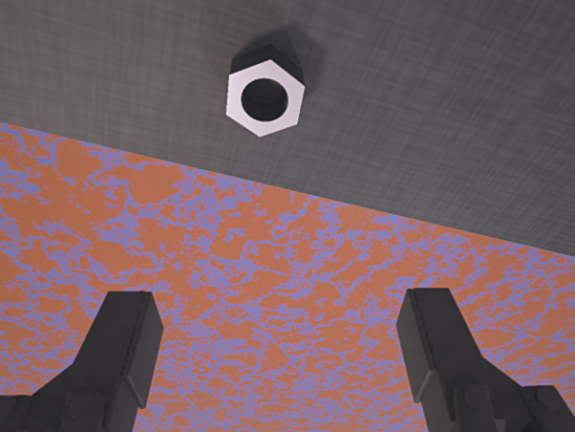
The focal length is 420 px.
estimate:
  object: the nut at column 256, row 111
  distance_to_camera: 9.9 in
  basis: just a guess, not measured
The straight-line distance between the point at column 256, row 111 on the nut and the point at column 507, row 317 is 62.1 in.
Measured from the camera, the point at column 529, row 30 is 7.2 in away.
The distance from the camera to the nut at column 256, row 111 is 7.8 in.
